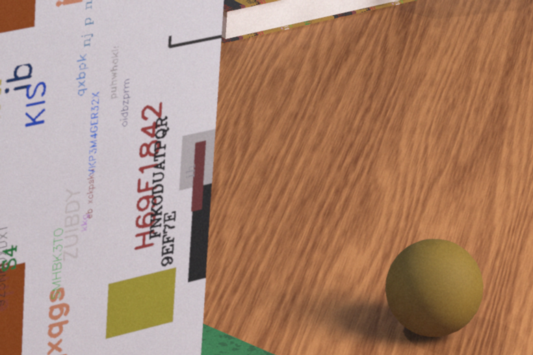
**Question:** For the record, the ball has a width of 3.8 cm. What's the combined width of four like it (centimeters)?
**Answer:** 15.2cm

